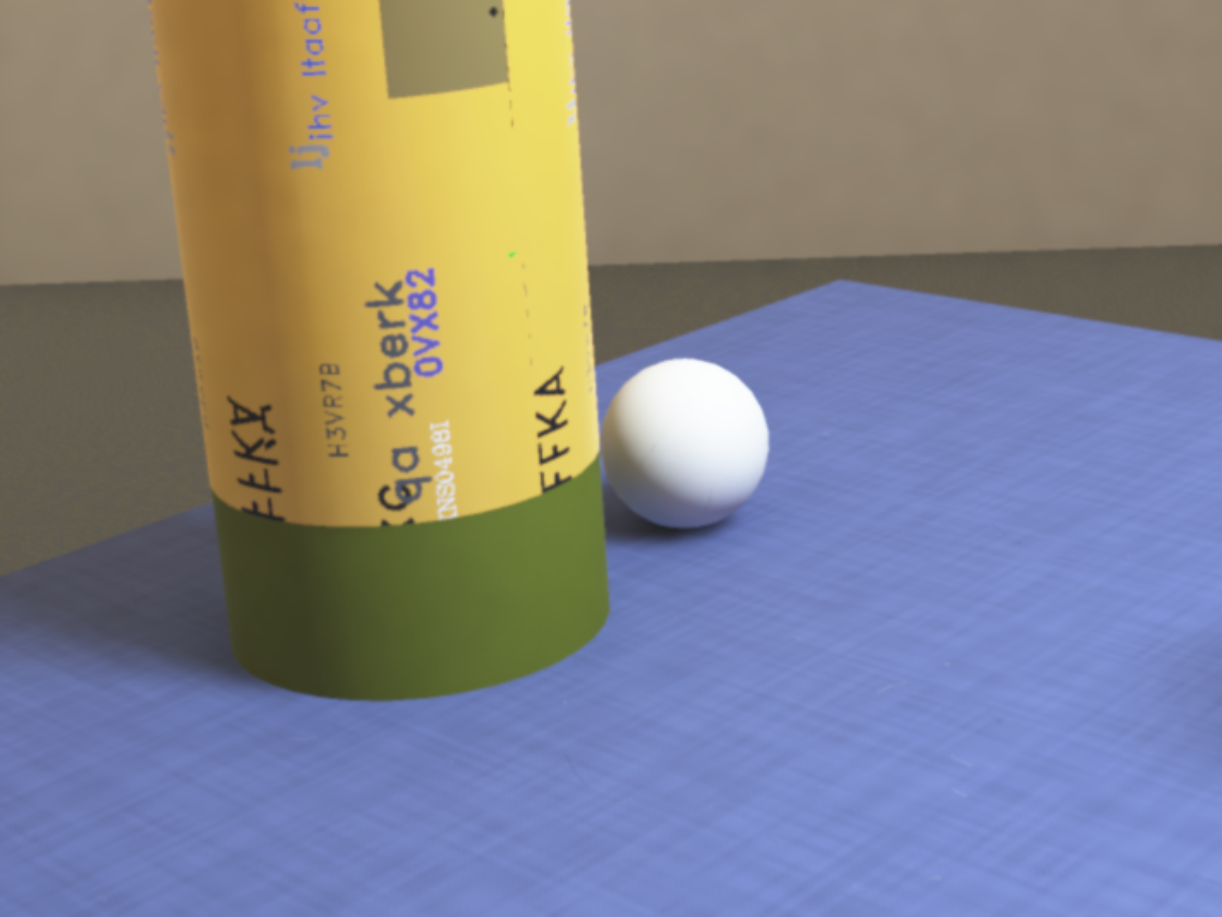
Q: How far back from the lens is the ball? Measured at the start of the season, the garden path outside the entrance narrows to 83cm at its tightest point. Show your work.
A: Actual size ≈ 4.1 cm
Opposite edges: (625, 502), (742, 385)
Size in the image = sqrt((742 - 625)^2 + (502 - 385)^2) = 165 px
Focal length ≈ 2080 px
Distance from the camera = focal length * actual size / size in the image = 2080 * 4.1 / 165 = 51.7 cm
